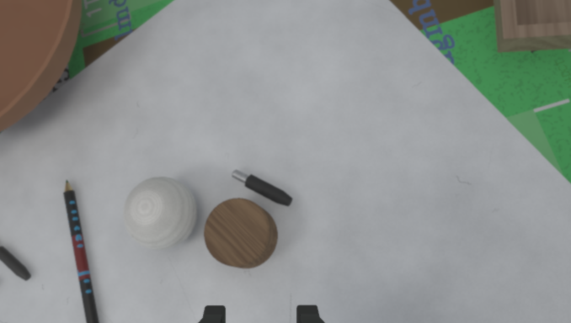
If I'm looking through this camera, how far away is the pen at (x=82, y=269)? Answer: approx. 321 mm
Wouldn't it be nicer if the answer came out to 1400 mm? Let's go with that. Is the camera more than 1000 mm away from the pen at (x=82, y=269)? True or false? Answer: false
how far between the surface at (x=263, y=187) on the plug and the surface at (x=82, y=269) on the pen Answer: approx. 124 mm
